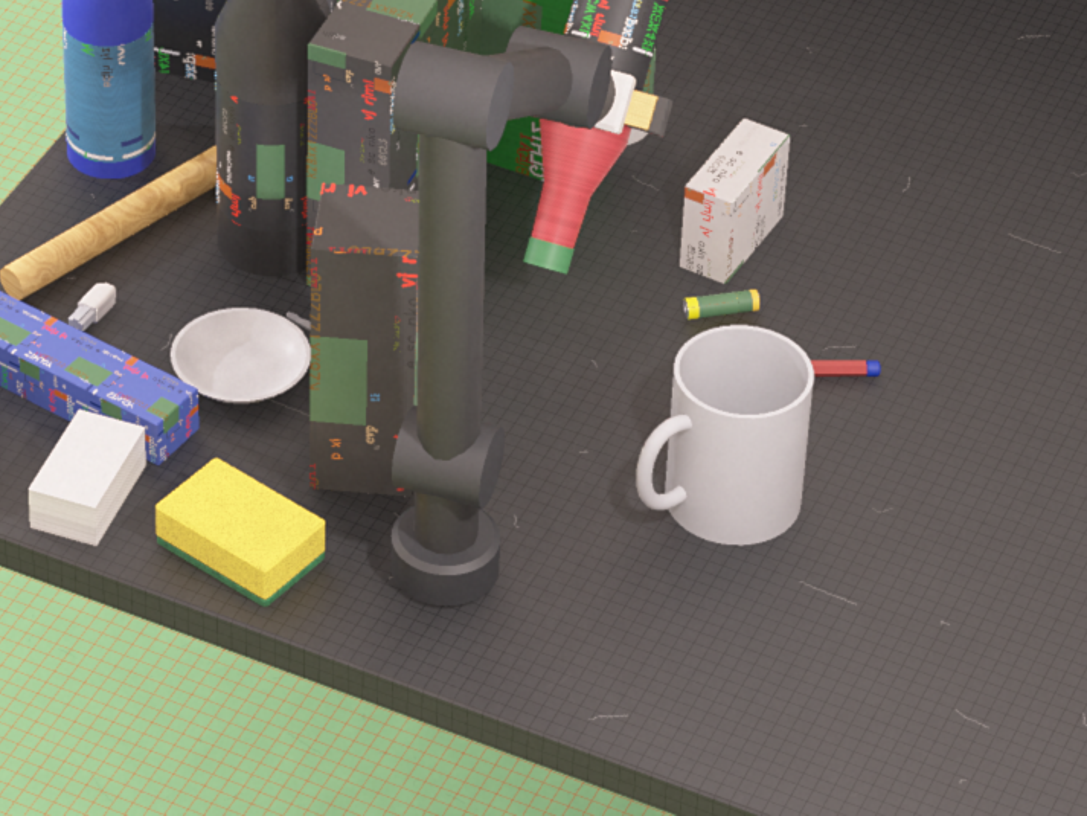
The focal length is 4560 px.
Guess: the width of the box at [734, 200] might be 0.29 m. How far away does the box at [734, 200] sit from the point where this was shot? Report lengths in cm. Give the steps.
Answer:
Physical size: about 11.5 cm
Opposite edges: (680, 265), (787, 136)
Apparent size = sqrt((787 - 680)^2 + (265 - 136)^2) = 168 px
Depth = focal length * physical size / apparent size = 4560 * 11.5 / 168 = 312.1 cm
